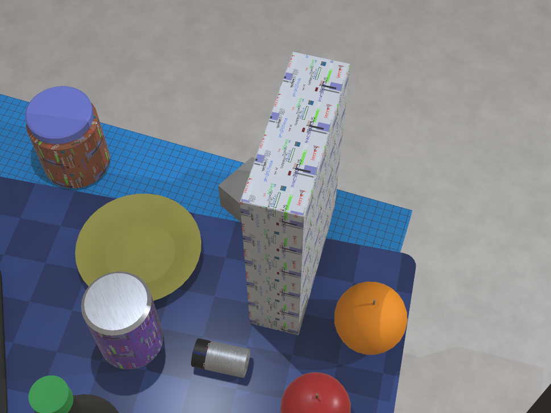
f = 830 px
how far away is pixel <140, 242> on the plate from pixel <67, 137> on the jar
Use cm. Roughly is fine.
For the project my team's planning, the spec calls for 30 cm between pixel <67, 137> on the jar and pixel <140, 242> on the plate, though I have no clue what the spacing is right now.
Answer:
16 cm
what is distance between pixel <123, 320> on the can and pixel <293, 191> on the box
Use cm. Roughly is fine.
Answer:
25 cm
